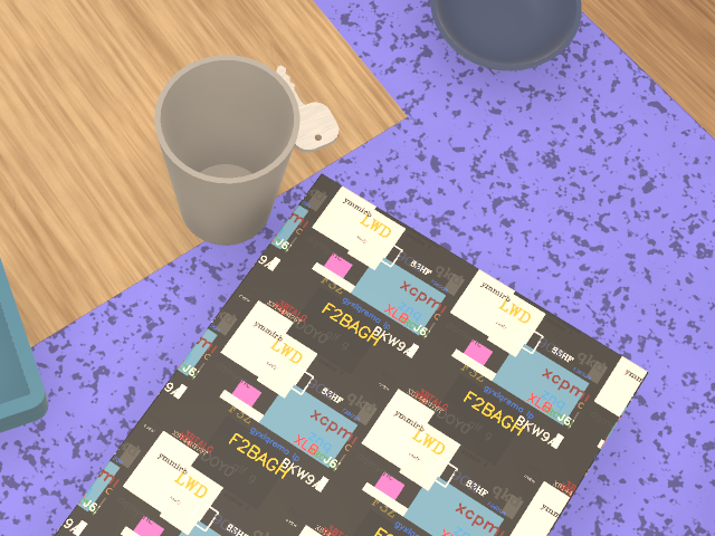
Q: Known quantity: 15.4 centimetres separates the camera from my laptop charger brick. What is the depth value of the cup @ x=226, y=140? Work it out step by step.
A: Actual size ≈ 6.9 cm
Edges: (166, 167), (299, 127)
Size in the image = sqrt((299 - 166)^2 + (167 - 127)^2) = 139 px
Focal length ≈ 1660 px
Depth = focal length * actual size / size in the image = 1660 * 6.9 / 139 = 82.4 cm
